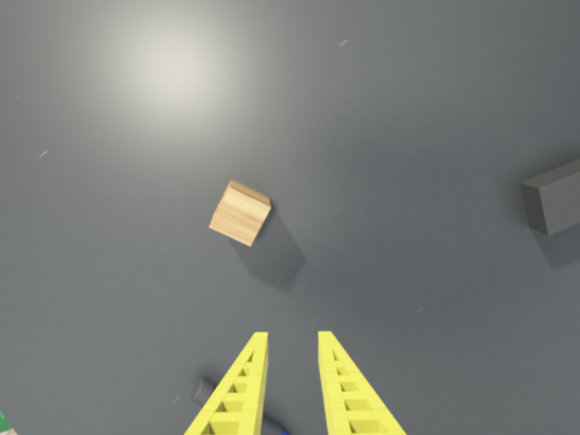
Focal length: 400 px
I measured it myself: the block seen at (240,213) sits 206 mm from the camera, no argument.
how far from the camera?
206 mm
